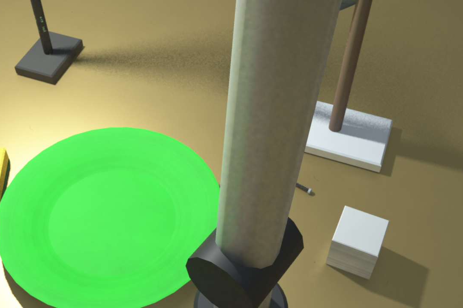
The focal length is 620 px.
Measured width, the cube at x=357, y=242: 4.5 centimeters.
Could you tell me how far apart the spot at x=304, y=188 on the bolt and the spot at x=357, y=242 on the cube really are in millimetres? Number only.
111
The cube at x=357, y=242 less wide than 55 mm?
Yes
